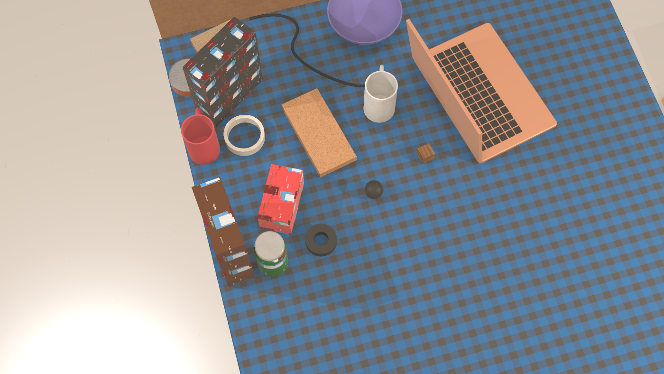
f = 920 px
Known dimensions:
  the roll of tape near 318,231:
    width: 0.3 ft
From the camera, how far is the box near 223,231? Roughly 8 ft.
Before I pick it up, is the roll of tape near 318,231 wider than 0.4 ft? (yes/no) No.
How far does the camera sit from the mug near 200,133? Roughly 9.4 ft.
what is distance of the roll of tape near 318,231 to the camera Roughly 9 ft.
